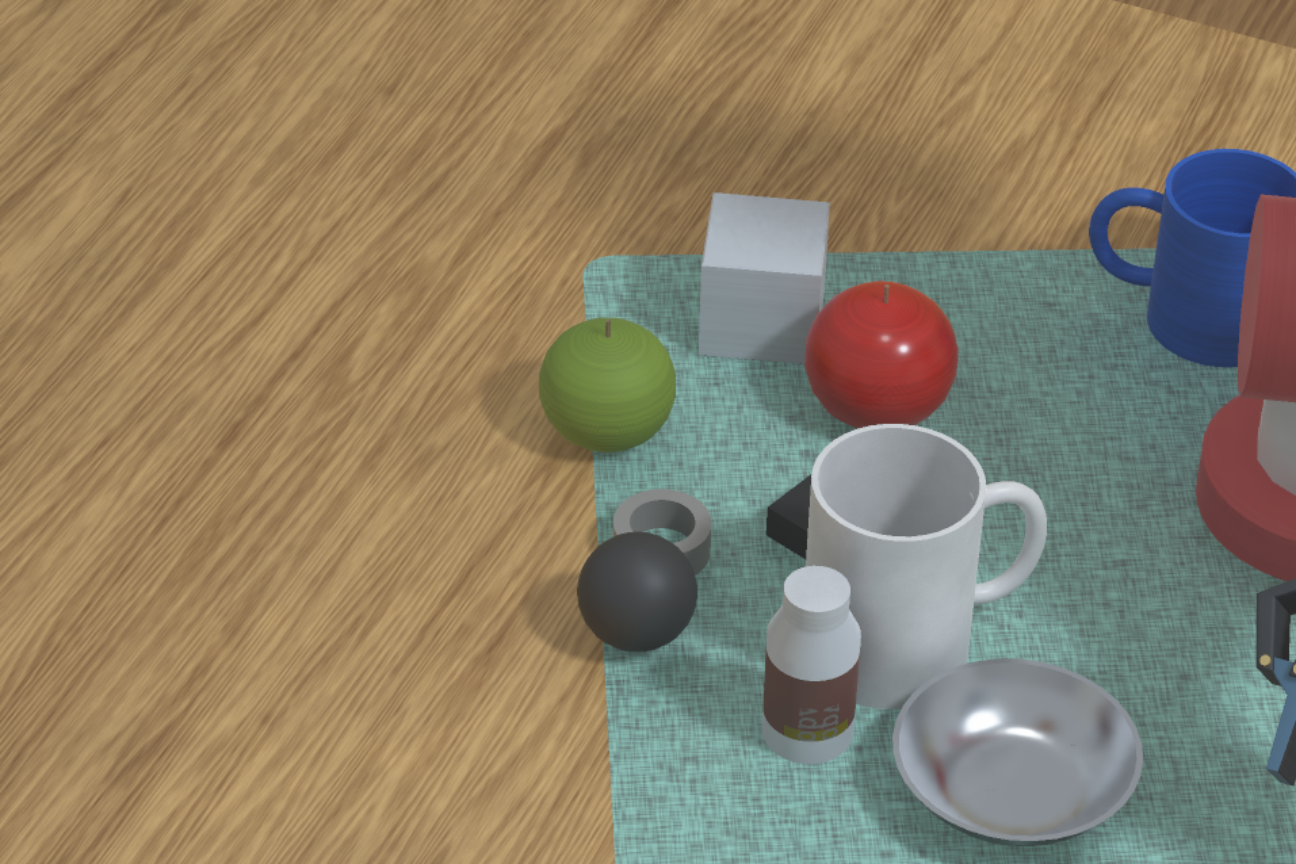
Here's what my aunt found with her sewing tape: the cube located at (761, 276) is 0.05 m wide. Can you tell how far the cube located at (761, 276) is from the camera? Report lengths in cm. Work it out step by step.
Actual size: about 5.0 cm, as given
Opposite edges: (702, 273), (823, 283)
Size in pixels = sqrt((823 - 702)^2 + (283 - 273)^2) = 121 px
Focal length: about 3550 px
Depth = focal length * actual size / size in pixels = 3550 * 5.0 / 121 = 146.7 cm
